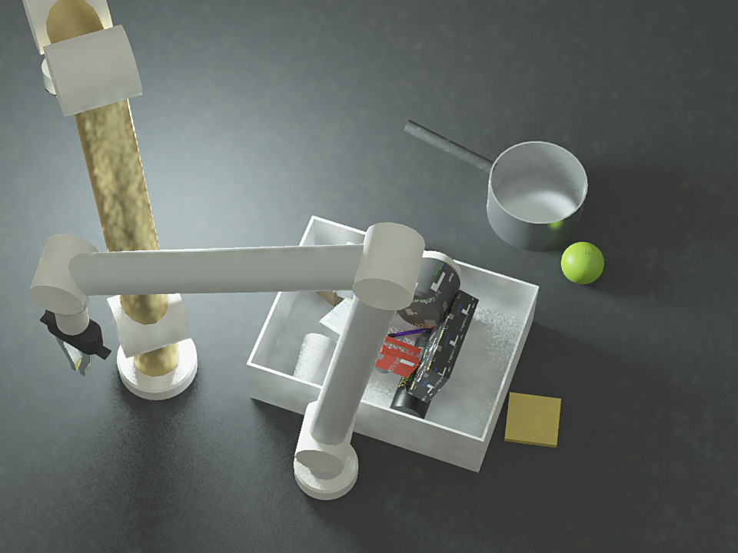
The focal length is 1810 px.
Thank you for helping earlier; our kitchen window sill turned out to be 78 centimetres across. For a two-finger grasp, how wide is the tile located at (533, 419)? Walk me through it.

Distance from the camera ≈ 298.7 cm
Endpoints: (506, 416), (558, 423)
Apparent span = √((558 - 506)² + (423 - 416)²) = 52 px
Actual span = distance from the camera · apparent span / focal length = 298.7 · 52 / 1810 = 8.6 cm
